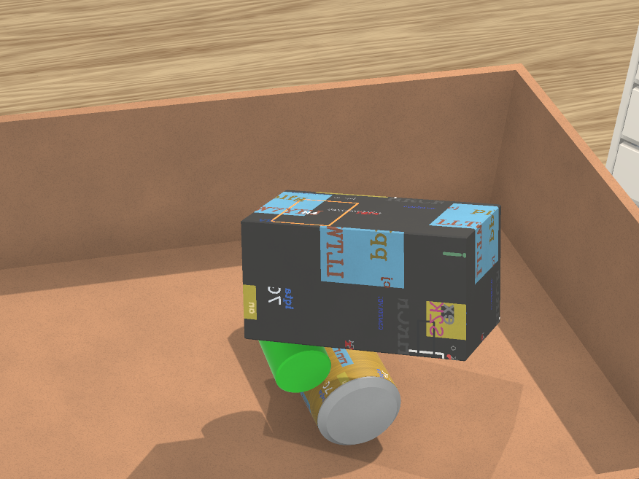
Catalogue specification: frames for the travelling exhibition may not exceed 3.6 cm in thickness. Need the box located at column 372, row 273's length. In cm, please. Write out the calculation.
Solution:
Depth ≈ 112.3 cm
Edge pixels: (242, 266), (500, 283)
Apparent span = √((500 − 242)² + (283 − 266)²) = 259 px
Focal length ≈ 1990 px
Real span = depth × apparent span ÷ focal length = 112.3 × 259 ÷ 1990 = 14.6 cm
